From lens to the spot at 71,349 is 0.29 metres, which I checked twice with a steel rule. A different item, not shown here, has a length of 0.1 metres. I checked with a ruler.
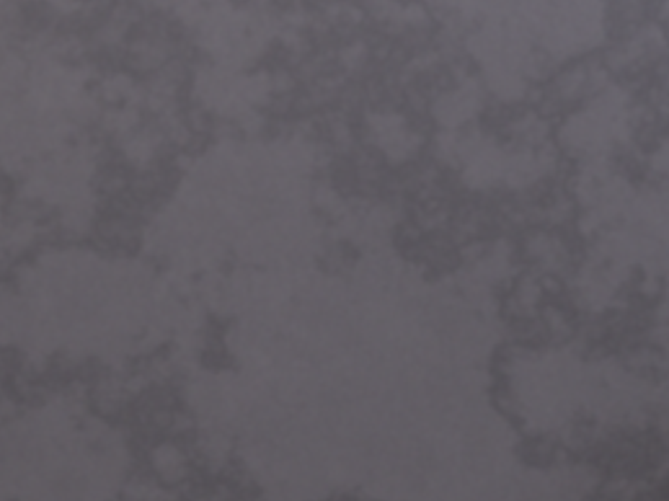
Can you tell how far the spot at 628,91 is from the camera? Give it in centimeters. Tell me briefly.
28 cm from the camera.
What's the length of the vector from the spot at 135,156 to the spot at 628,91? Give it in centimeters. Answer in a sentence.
It comes to 10.3 cm.
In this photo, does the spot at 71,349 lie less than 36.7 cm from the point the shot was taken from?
yep
